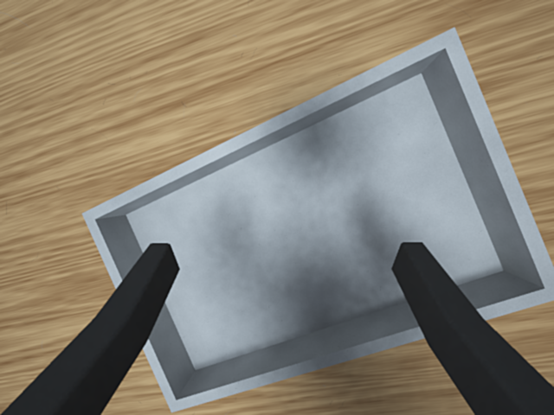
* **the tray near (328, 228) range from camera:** 0.161 metres
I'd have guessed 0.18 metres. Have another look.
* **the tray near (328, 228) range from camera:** 0.161 metres
